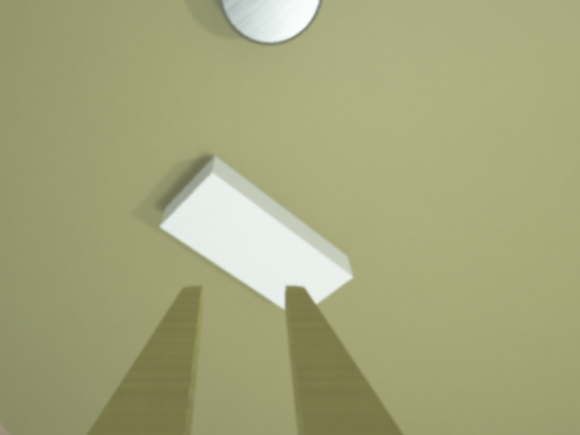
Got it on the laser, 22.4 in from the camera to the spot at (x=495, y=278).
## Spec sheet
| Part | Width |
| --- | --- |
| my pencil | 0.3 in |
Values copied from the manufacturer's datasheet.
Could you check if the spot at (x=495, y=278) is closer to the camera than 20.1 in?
nope
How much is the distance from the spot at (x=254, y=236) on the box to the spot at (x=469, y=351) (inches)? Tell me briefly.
I get 14.6 in.
